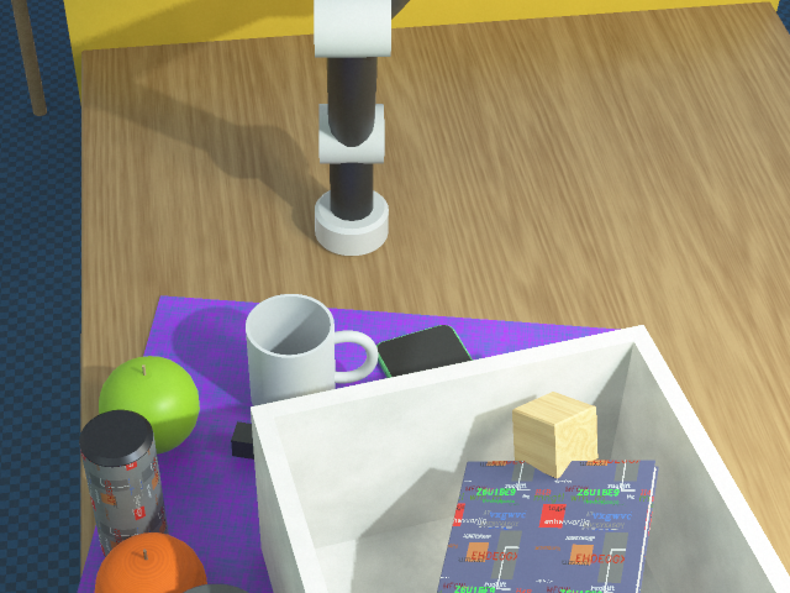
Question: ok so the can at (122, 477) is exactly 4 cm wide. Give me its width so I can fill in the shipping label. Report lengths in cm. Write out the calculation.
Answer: True span ≈ 4.0 cm (from the question)
Answer: 4.0 cm
